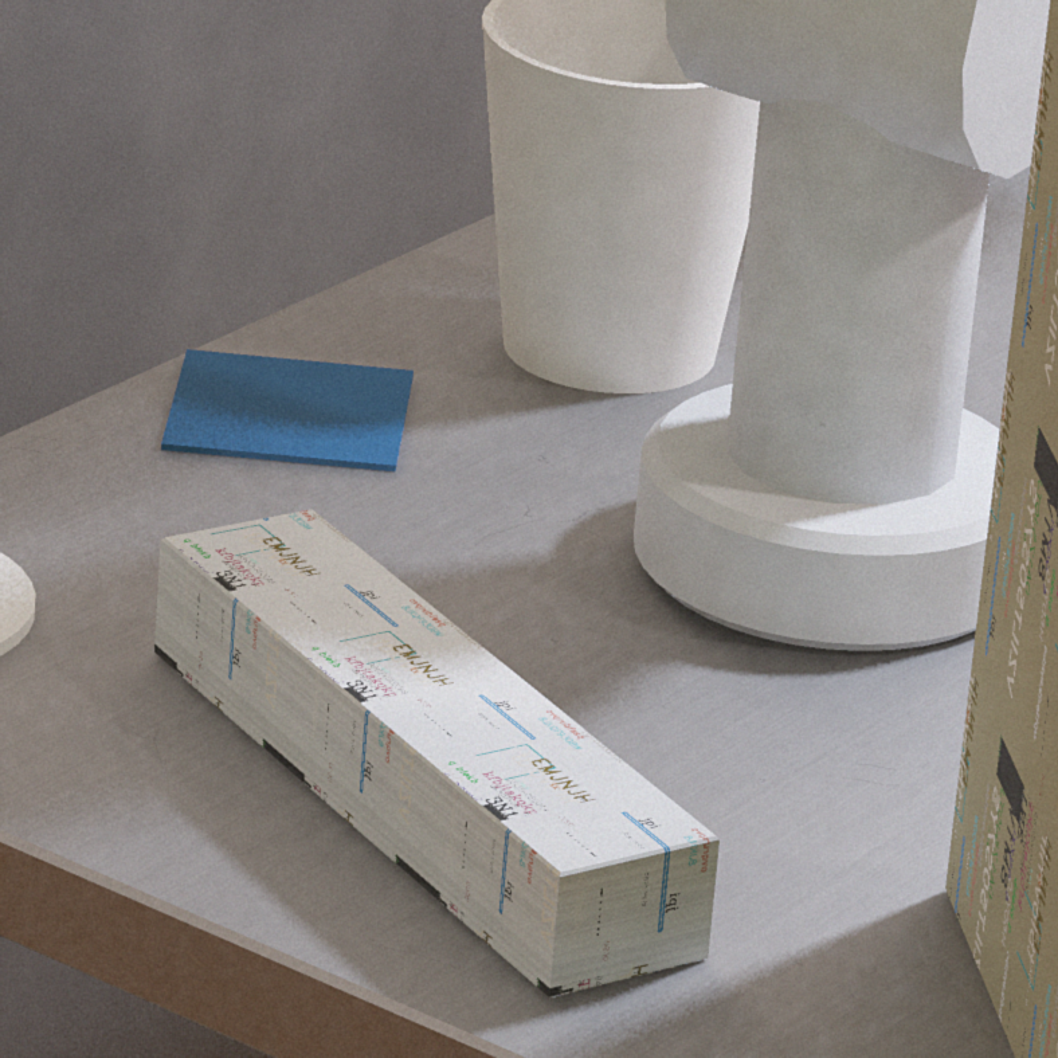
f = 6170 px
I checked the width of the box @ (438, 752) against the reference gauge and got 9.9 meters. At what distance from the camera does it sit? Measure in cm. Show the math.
9.9 meters can't be right, so I'll go by the picture.
Physical span ≈ 5.7 cm
Edge pixels: (363, 834), (502, 664)
Span in the image = √((502 - 363)² + (834 - 664)²) = 220 px
Depth = focal length × physical span / span in the image = 6170 × 5.7 / 220 = 159.9 cm
